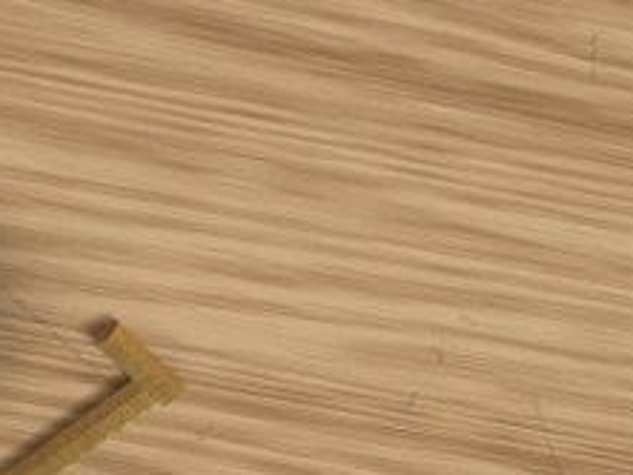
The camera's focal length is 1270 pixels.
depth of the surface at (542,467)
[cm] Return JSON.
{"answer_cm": 21.8}
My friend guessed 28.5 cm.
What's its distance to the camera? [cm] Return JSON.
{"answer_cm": 21.8}
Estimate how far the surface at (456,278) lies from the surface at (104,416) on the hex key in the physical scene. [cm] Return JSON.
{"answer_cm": 6.2}
